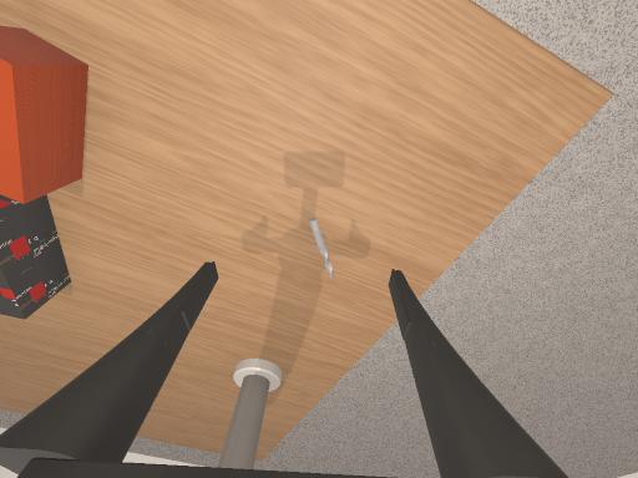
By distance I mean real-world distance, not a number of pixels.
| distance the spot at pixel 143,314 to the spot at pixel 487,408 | 0.49 m |
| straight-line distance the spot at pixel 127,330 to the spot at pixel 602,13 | 1.482 m |
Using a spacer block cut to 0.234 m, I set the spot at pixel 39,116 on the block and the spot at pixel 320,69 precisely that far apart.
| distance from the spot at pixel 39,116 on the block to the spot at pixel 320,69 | 0.234 m |
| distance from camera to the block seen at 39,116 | 0.208 m |
